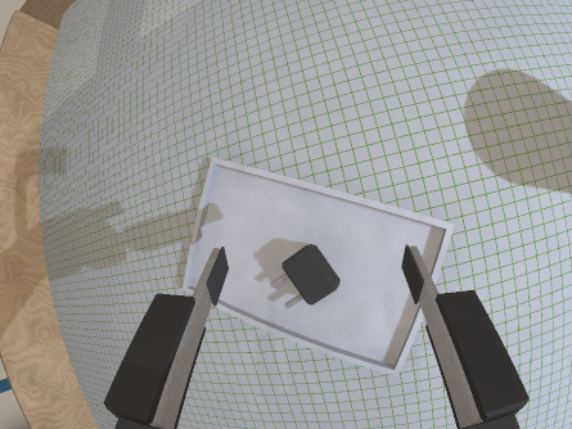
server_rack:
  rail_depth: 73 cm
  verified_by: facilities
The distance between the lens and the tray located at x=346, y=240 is 21.1 cm.
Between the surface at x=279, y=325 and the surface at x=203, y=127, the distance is 18.8 cm.
